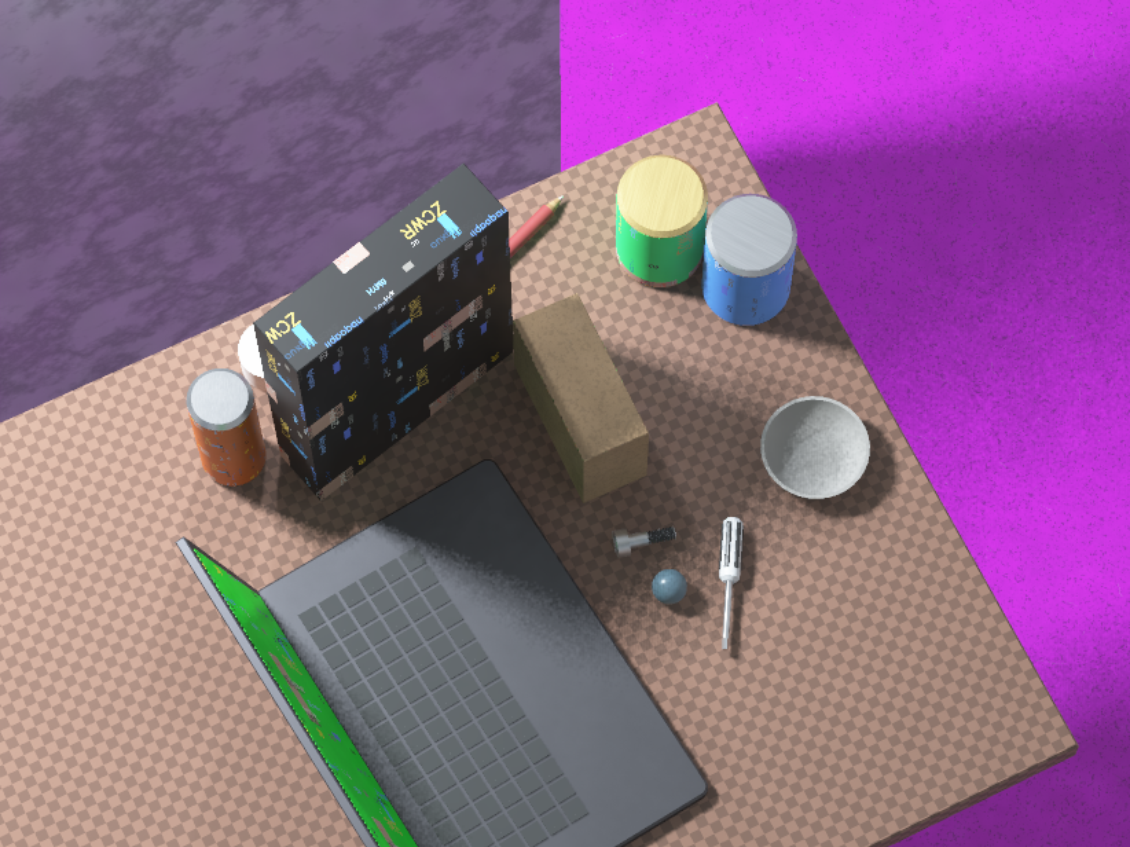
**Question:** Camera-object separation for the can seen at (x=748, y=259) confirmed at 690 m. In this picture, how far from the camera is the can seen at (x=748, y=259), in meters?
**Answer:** I think there's been a mix-up: it looks like 3.02 m, not 690 m.

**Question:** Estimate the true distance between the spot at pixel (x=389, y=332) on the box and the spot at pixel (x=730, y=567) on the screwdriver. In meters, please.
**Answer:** 0.36 m

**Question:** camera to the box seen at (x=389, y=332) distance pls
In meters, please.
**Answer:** 2.86 m

